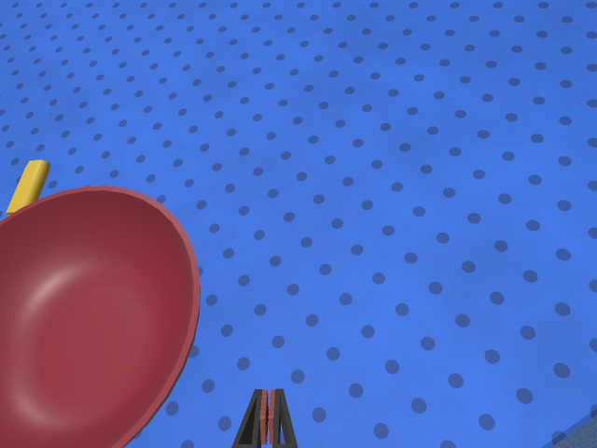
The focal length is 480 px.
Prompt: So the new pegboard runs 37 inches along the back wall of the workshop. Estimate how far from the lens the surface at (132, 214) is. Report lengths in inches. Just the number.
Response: 10.1

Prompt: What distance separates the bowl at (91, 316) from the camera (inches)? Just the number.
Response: 10.1

